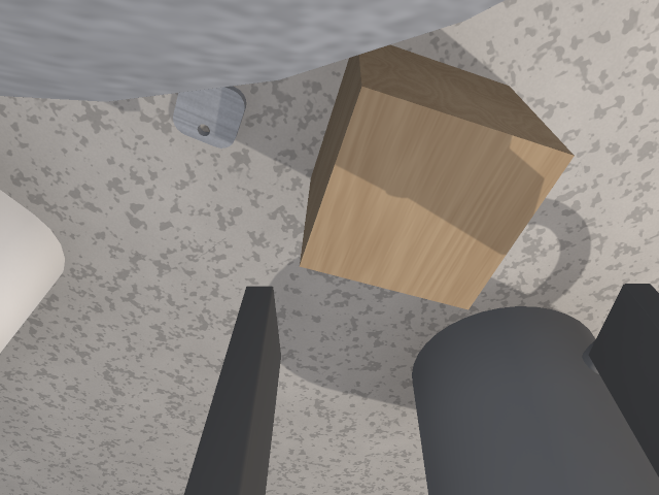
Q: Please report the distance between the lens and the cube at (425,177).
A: 103 mm
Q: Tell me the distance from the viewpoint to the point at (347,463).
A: 271 mm
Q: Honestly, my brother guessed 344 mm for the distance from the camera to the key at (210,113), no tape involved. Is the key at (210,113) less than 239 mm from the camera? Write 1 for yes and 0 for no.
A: 1
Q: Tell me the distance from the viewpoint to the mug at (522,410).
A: 155 mm
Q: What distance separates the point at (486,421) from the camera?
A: 159 mm
